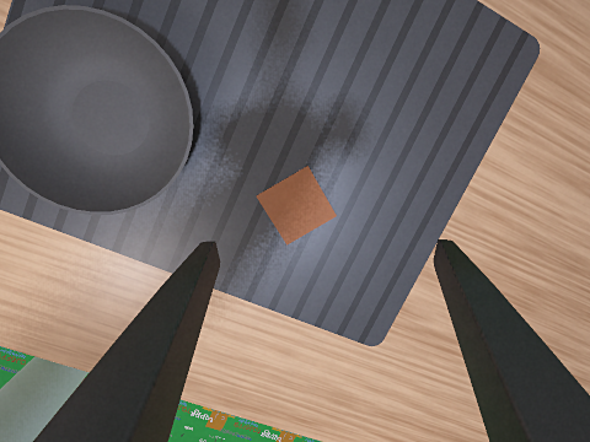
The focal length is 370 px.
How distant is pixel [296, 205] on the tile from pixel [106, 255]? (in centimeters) 20.7cm.
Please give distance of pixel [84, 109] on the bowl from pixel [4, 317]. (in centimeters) 23.9cm.
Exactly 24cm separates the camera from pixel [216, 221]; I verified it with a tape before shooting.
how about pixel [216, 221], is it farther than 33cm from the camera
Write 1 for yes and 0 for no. 0
